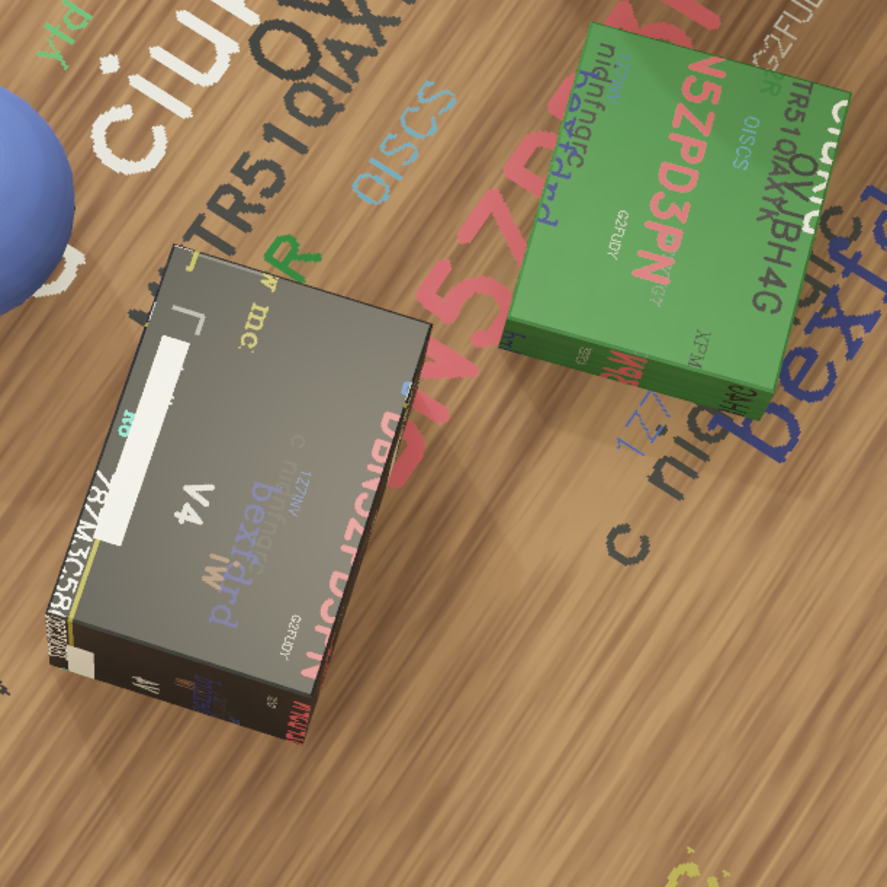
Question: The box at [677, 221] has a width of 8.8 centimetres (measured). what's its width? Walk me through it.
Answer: Actual size ≈ 8.8 cm, as given
So the width is 8.8 cm.
